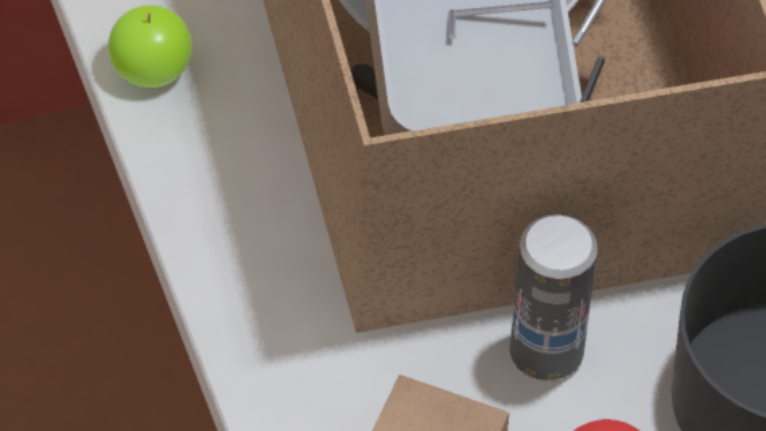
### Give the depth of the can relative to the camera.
The camera is 2.65 meters from the can.

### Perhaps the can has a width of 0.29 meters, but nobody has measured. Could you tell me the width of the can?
I'd put it at 0.05 meters.

